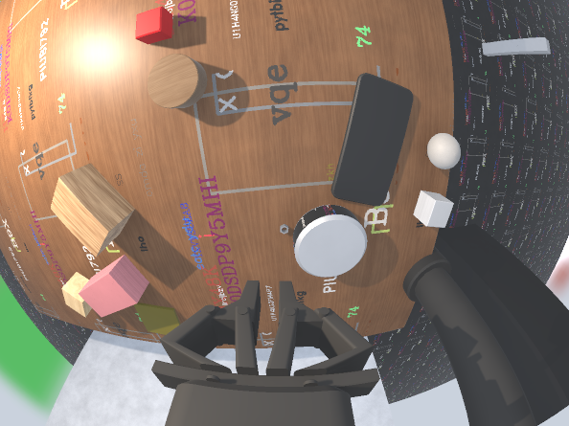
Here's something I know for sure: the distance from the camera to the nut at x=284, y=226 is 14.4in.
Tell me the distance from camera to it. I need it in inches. 14.4in.
